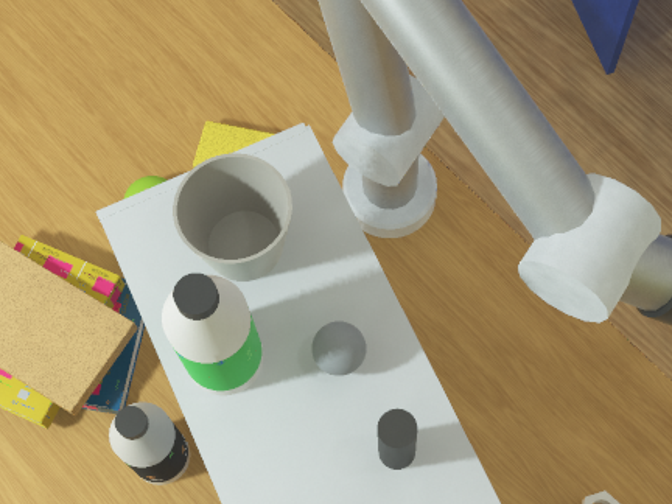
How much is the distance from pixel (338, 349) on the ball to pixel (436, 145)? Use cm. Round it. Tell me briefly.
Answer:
roughly 120 centimeters
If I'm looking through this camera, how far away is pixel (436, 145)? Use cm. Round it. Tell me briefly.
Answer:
Depth: 209 centimeters.
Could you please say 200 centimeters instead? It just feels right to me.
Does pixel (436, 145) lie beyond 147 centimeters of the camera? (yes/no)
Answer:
yes
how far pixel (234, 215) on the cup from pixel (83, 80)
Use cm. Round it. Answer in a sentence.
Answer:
It comes to 53 centimeters.
